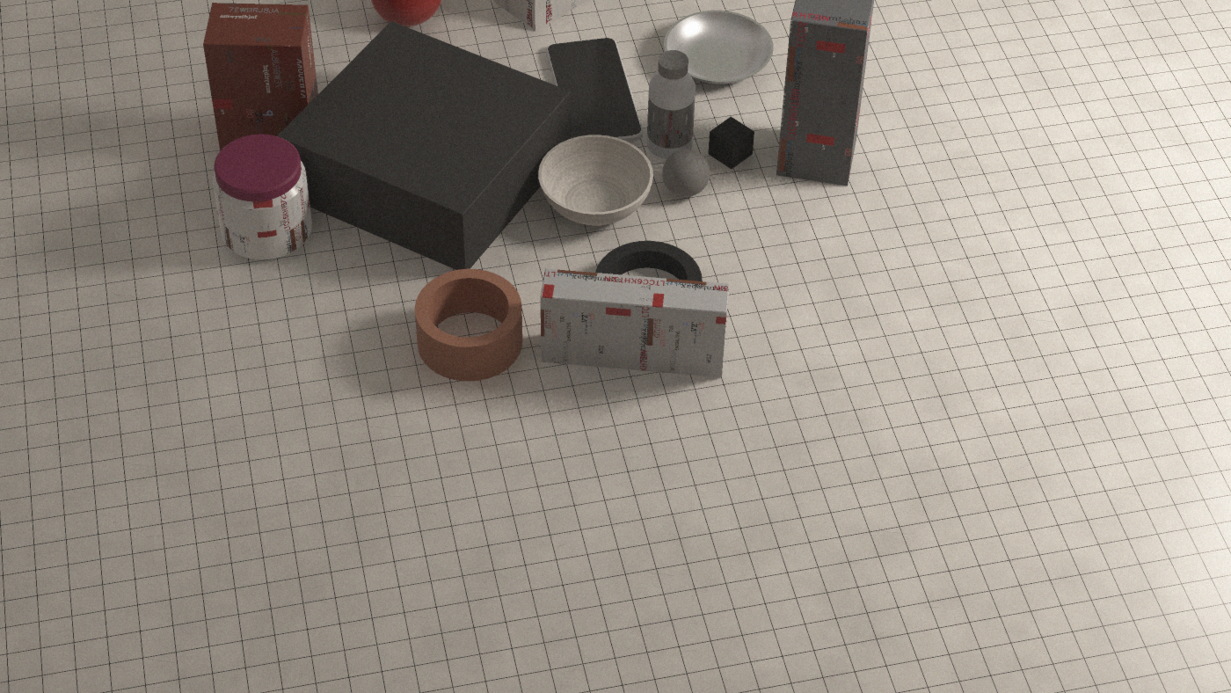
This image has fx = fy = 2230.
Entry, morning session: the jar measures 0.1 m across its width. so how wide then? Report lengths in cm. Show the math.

Actual size ≈ 10.0 cm (as stated)
Answer: 10.0 cm
